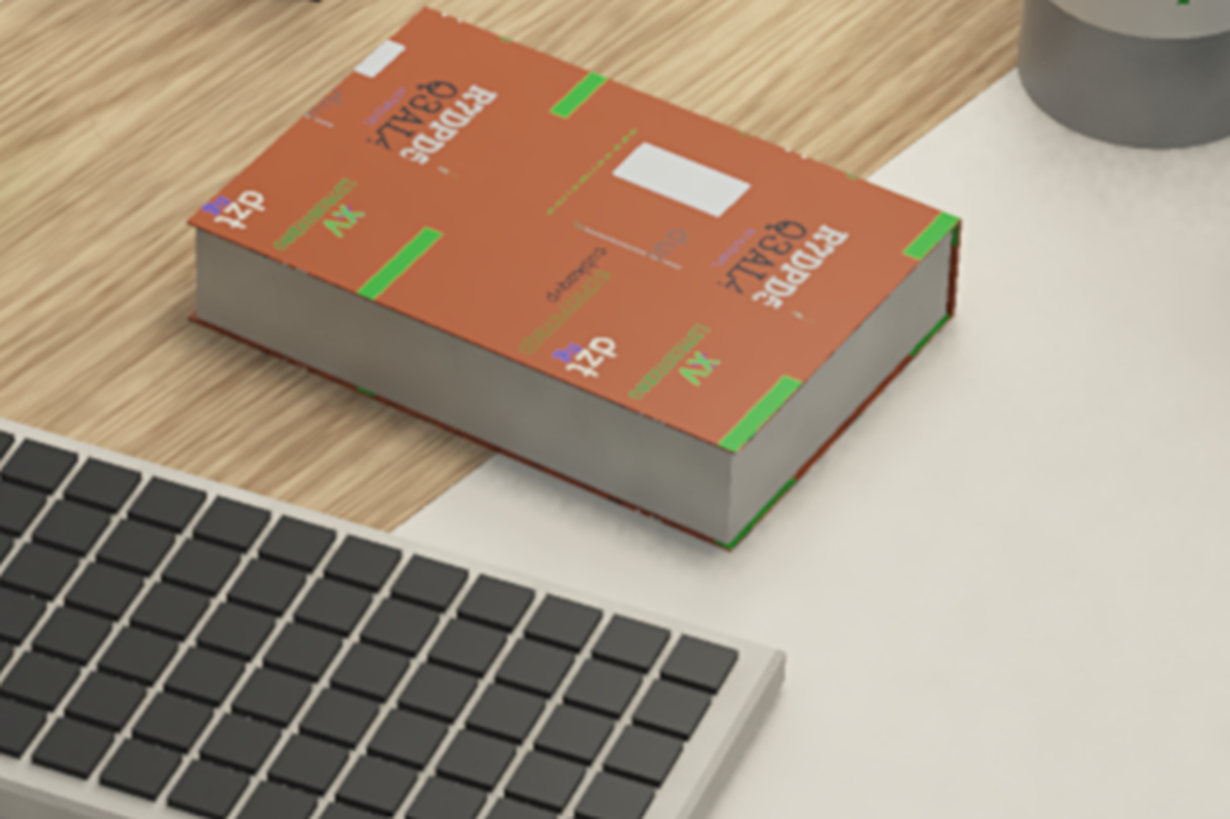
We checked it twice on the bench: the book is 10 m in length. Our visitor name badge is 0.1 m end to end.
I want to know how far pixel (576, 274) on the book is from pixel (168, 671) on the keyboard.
Close to 0.18 m.
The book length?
Roughly 0.18 m. The 10 m figure must have the wrong number or unit.
